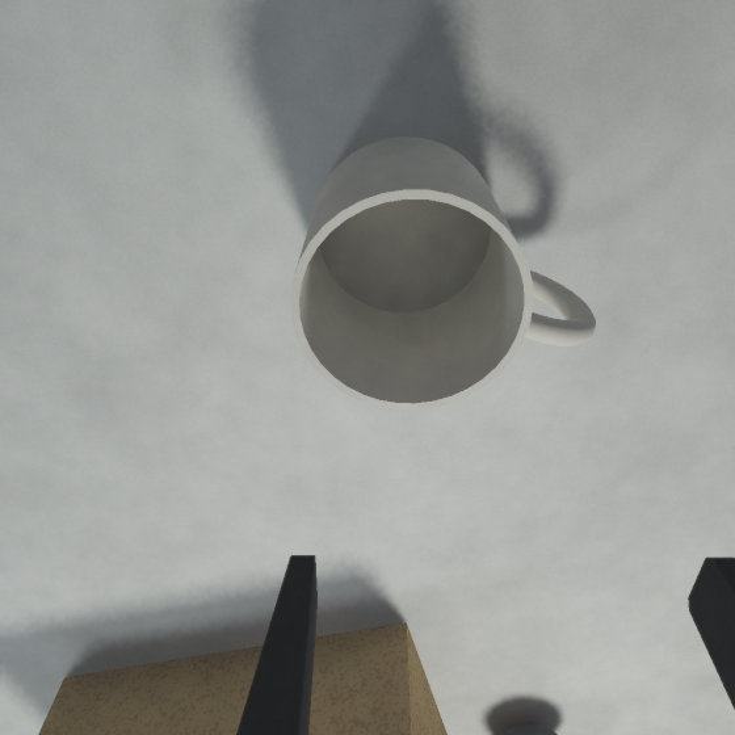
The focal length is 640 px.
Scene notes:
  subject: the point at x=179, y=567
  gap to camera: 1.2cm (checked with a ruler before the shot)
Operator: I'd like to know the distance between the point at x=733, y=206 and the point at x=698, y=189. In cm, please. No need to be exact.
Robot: It's about 2cm.
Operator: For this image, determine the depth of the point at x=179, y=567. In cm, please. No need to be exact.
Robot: About 40cm, going by the photo. Is 1.2cm a typo?
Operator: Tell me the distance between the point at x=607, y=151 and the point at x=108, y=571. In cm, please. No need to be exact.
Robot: About 37cm apart.
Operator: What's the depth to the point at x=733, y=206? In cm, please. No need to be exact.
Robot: Roughly 28cm.
